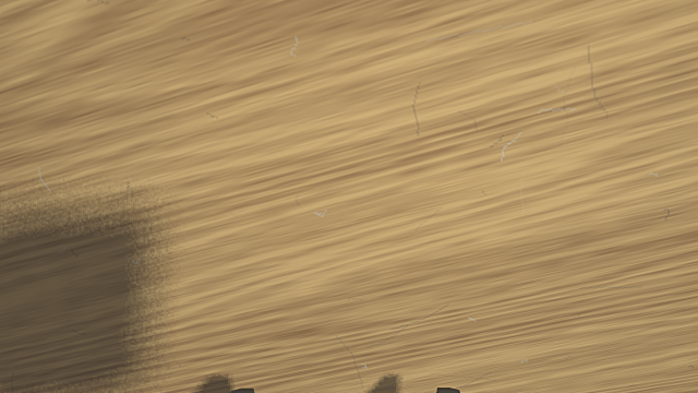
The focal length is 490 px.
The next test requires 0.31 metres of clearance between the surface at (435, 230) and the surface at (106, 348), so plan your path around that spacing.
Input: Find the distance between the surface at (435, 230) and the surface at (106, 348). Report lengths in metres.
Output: 0.096 metres
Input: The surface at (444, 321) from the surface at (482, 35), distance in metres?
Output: 0.075 metres
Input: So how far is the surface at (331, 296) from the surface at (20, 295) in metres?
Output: 0.078 metres
